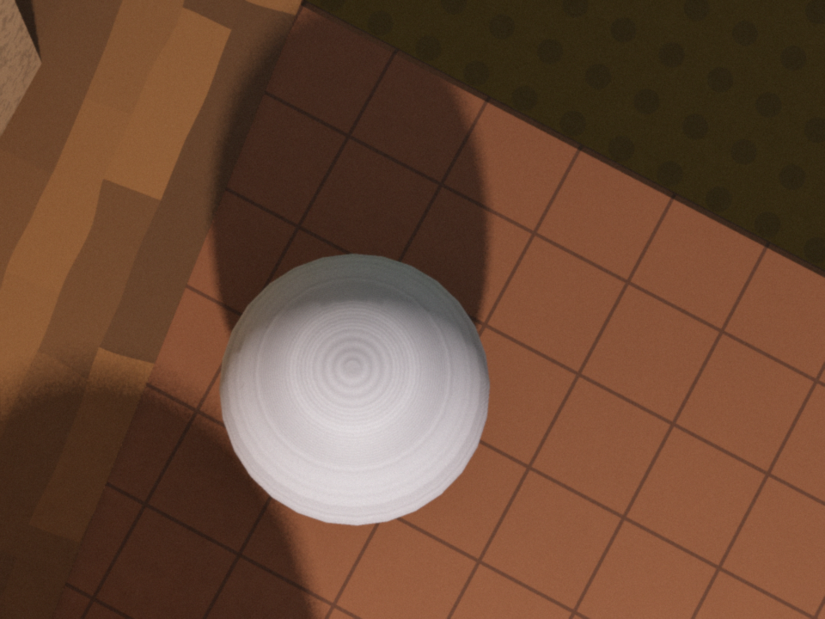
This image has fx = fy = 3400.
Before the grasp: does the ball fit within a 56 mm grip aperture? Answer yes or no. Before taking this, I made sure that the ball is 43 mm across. Yes.
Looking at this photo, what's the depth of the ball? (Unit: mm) The depth is 529 mm.
